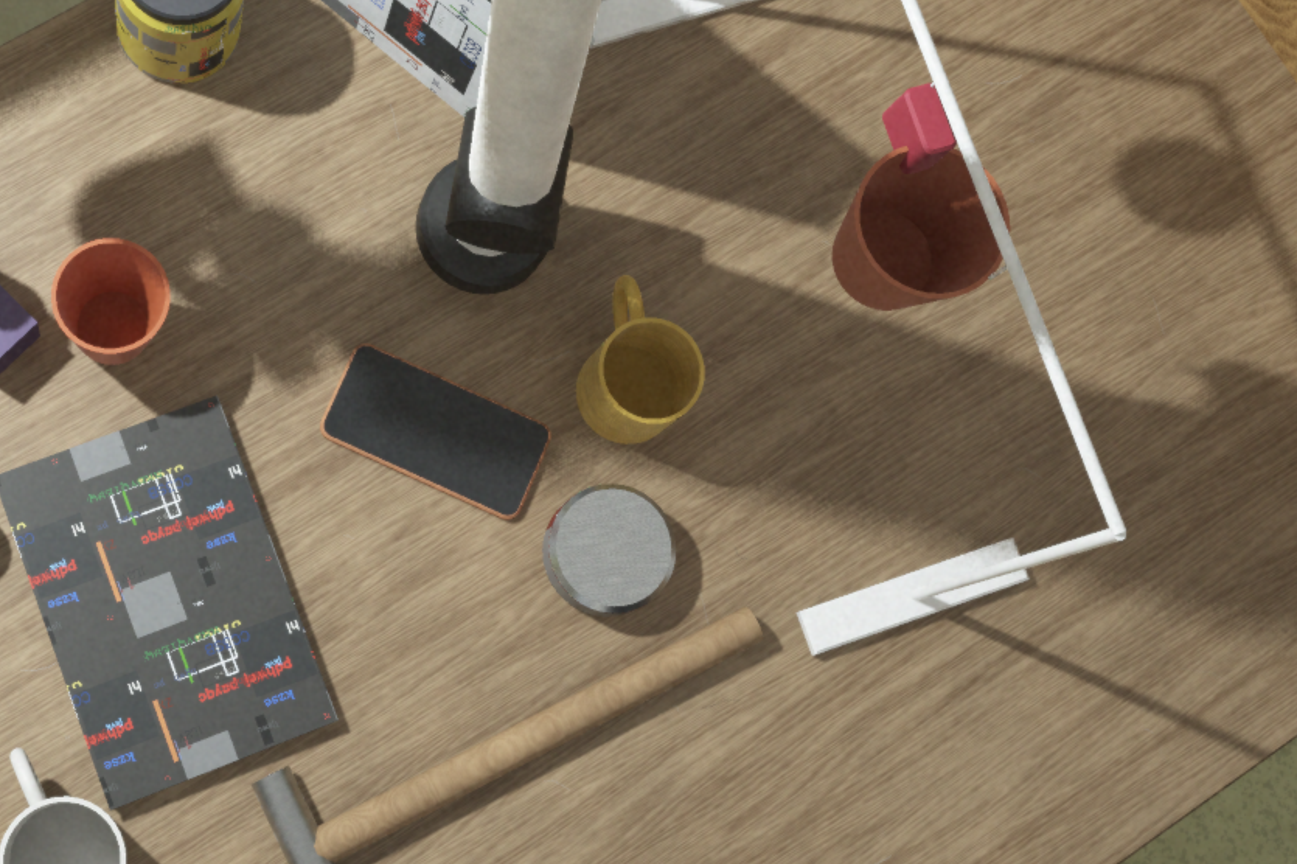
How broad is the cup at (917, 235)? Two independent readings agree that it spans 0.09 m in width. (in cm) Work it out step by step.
True size ≈ 9.0 cm (your figure)
So the width is 9.0 cm.
